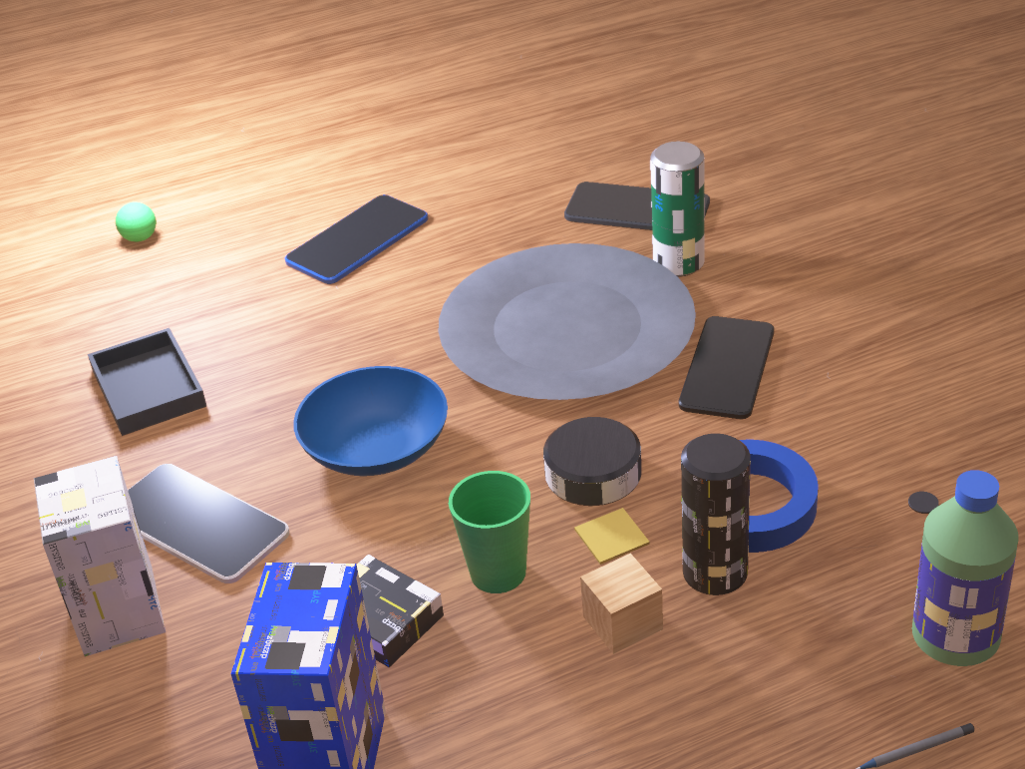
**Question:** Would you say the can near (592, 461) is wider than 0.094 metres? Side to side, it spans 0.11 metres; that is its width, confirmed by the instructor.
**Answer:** Yep

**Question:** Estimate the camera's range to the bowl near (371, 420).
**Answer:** About 1.906 metres

